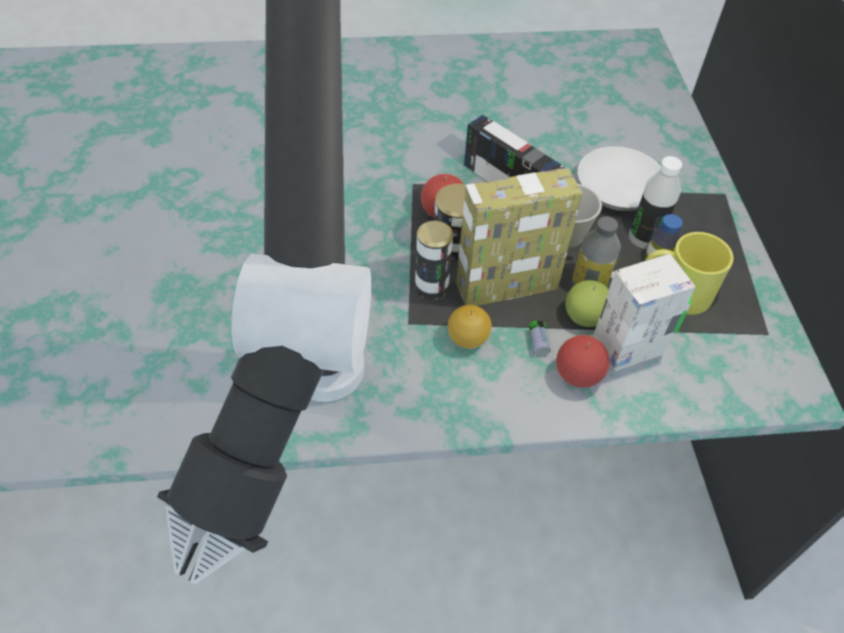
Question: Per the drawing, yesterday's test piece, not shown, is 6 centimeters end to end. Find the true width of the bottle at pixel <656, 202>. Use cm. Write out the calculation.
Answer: Distance ≈ 128.7 cm
Edges: (641, 196), (673, 208)
Size in pixels = √((673 - 641)² + (208 - 196)²) = 34 px
Focal length ≈ 800 px
Real size = distance × size in pixels / focal length = 128.7 × 34 / 800 = 5.5 cm
